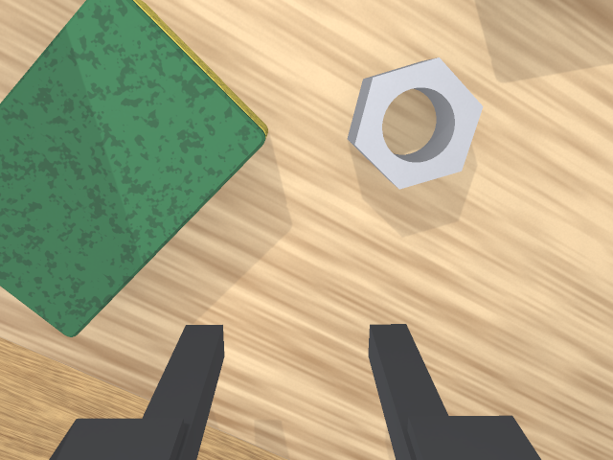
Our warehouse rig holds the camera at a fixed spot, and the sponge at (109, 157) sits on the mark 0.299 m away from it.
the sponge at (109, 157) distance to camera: 0.299 m
